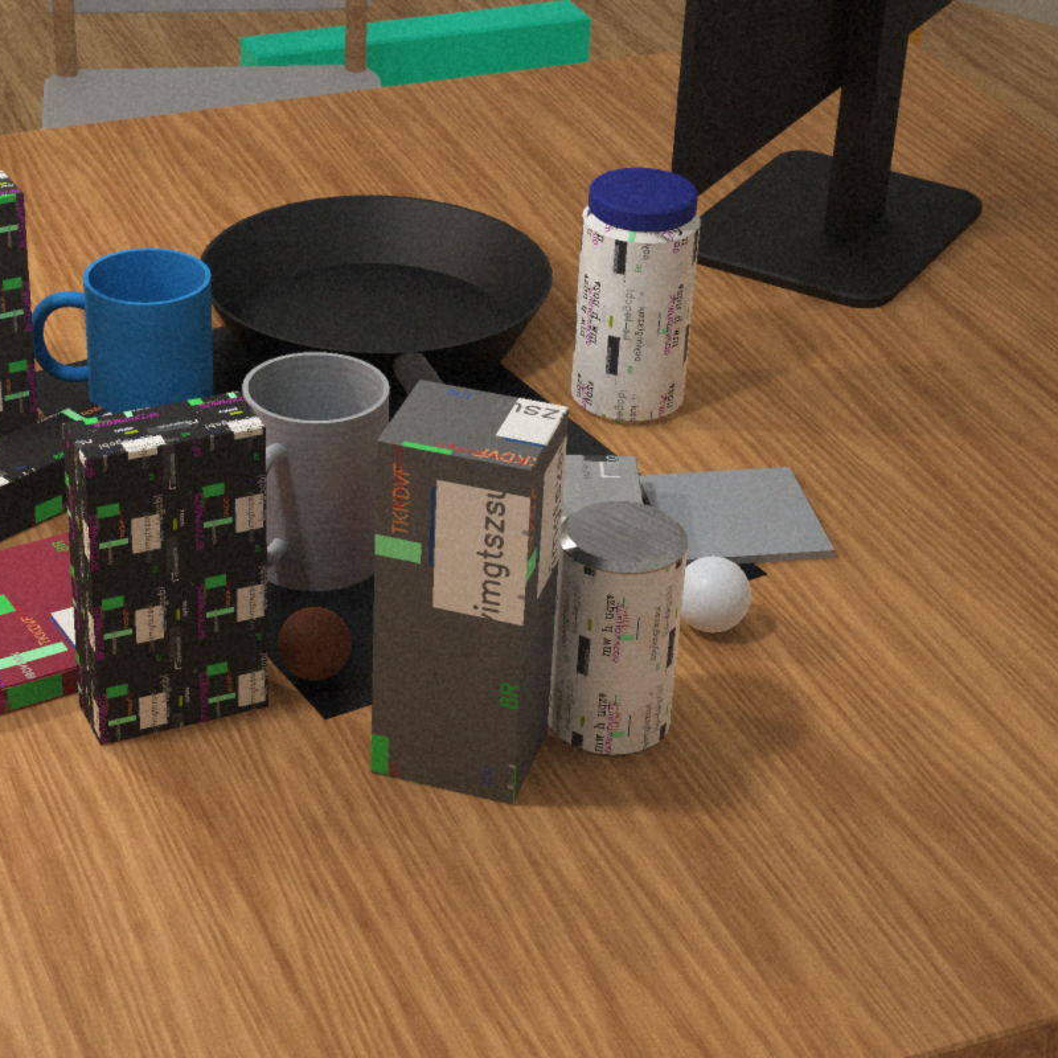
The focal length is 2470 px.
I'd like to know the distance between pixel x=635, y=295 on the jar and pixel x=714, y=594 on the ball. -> 0.25 meters
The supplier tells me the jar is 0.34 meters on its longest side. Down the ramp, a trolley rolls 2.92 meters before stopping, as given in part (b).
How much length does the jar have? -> Based on your figure, 0.34 meters.
